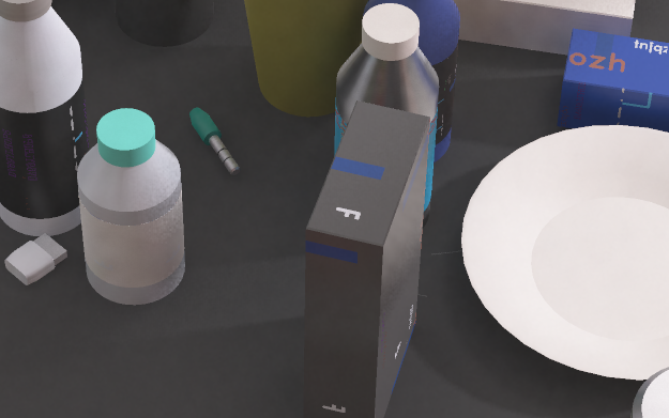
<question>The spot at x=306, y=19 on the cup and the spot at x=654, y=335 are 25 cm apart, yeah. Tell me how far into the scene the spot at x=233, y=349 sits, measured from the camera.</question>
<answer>119.9 cm</answer>
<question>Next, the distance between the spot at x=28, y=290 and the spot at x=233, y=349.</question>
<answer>11.5 cm</answer>
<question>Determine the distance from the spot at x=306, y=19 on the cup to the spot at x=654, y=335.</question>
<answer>25 cm</answer>
